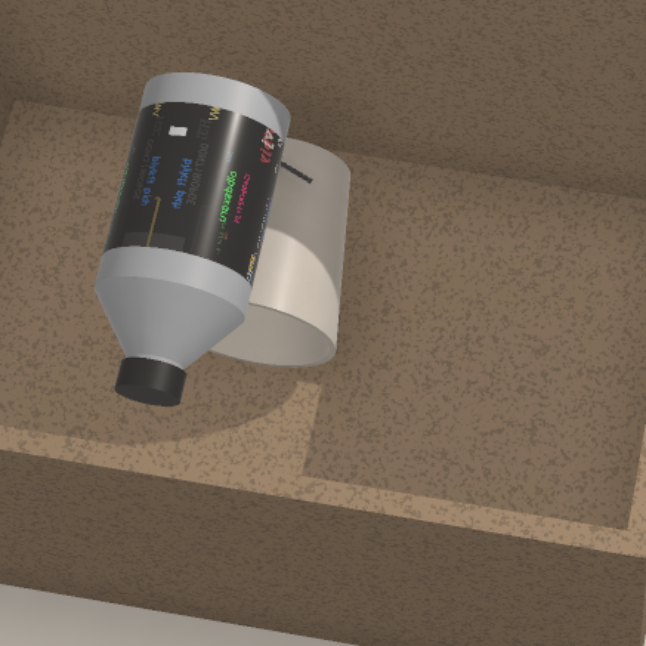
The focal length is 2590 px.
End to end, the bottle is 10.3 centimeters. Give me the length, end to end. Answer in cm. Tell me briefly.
10.3 centimeters end to end.

